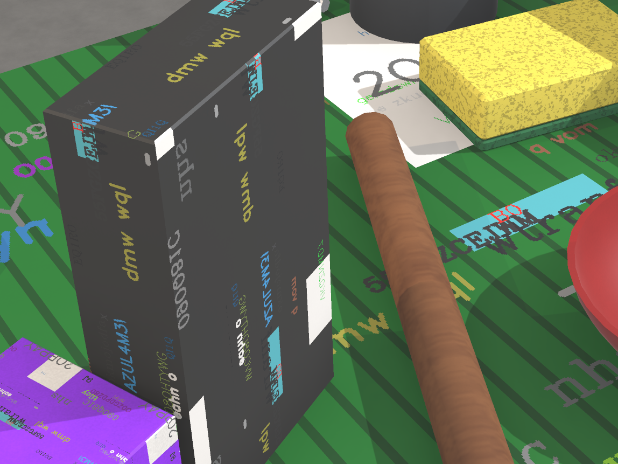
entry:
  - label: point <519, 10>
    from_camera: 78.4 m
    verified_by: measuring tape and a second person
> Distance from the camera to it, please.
That 78.4 m doesn't fit this picture. I'd estimate 78.4 cm.
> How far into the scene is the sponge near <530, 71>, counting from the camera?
around 66.5 cm
